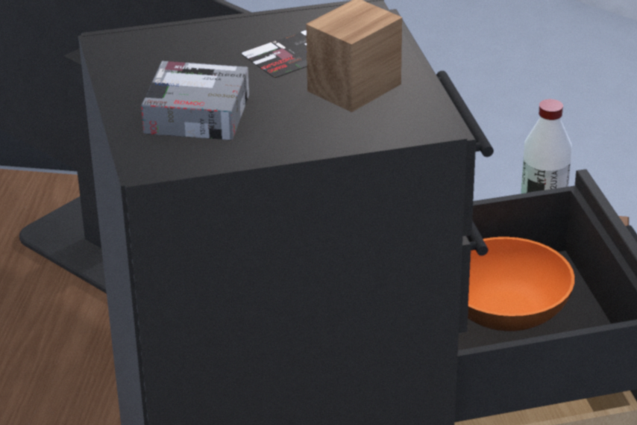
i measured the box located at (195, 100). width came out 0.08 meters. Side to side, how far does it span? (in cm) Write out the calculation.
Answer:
Physical size ≈ 8.0 cm (as stated)
No estimate is needed, so the answer is 8.0 cm.
